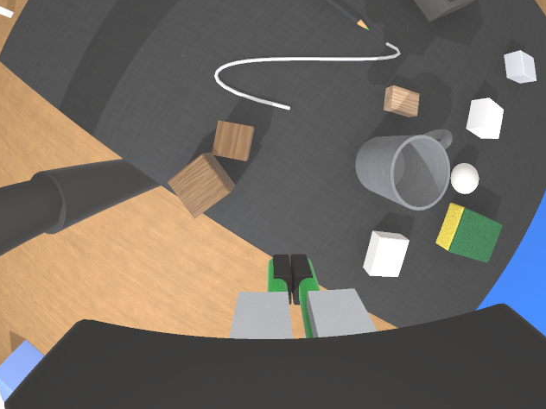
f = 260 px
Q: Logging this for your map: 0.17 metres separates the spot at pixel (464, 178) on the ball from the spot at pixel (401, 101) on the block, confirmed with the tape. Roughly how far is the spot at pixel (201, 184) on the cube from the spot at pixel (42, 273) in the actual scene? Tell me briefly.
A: 2.122 metres
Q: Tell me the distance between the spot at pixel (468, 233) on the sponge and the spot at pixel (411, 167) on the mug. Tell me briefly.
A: I get 0.172 metres.
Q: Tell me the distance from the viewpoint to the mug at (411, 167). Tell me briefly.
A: The camera is 0.372 metres from the mug at (411, 167).
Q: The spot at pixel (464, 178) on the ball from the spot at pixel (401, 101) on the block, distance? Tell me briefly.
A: It comes to 0.17 metres.
